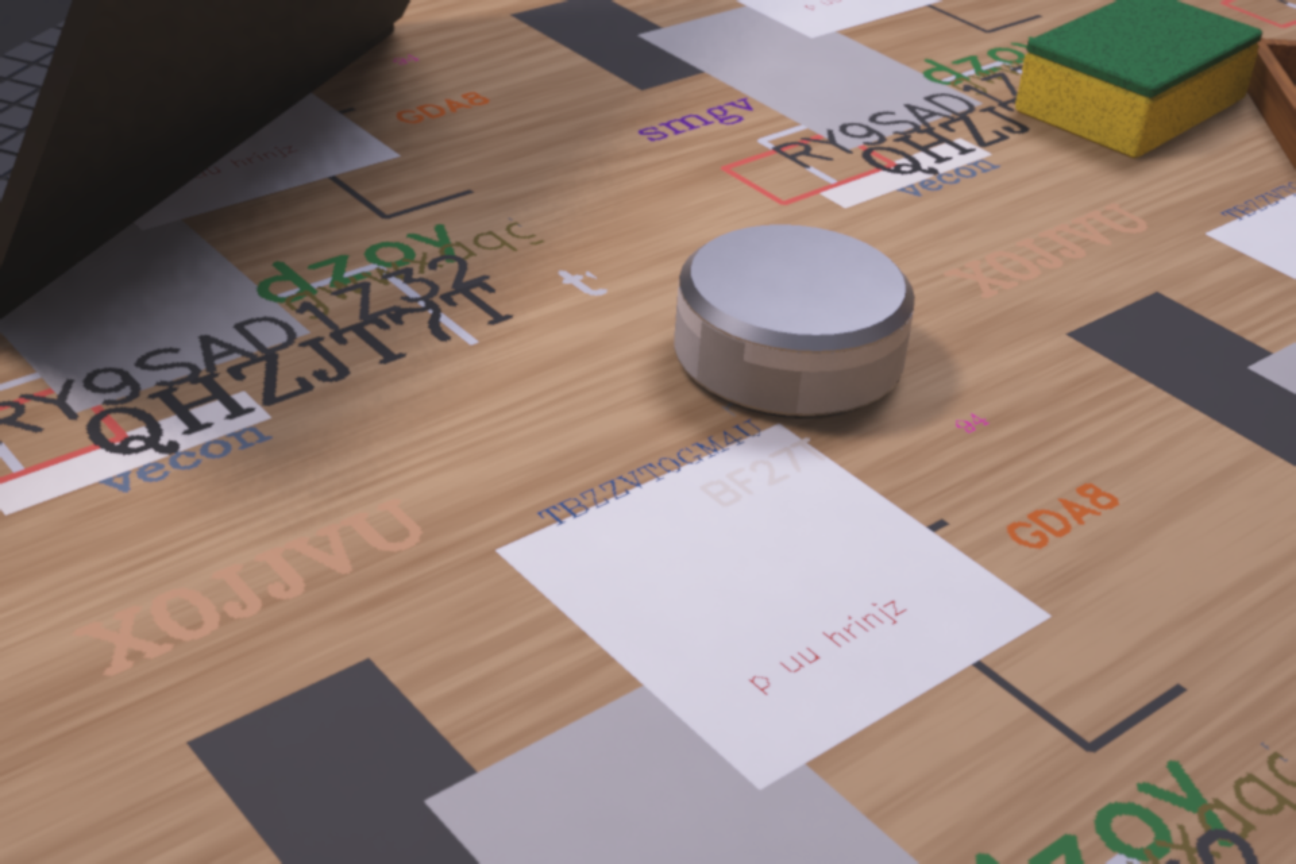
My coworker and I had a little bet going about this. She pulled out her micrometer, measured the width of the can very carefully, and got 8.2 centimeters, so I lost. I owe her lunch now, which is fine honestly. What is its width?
8.2 centimeters
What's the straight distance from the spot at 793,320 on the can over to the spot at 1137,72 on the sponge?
28.4 centimeters
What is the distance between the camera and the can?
59.9 centimeters
